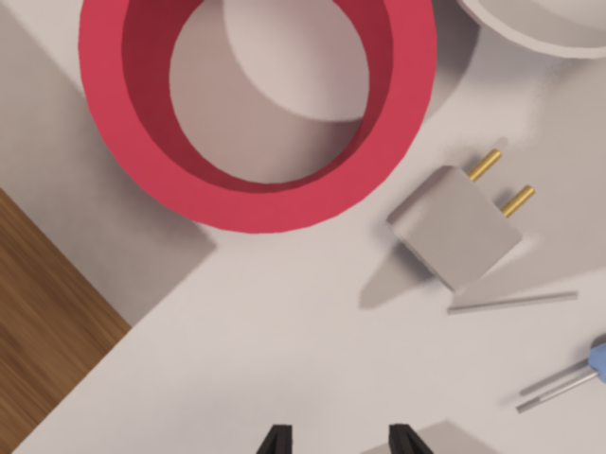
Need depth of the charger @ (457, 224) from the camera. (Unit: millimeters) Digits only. 168
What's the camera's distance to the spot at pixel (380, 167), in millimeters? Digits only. 135
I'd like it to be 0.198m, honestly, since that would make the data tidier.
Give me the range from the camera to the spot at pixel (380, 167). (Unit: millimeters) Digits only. 135
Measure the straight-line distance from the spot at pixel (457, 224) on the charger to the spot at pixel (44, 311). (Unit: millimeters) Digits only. 145
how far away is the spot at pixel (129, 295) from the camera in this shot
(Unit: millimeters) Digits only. 190
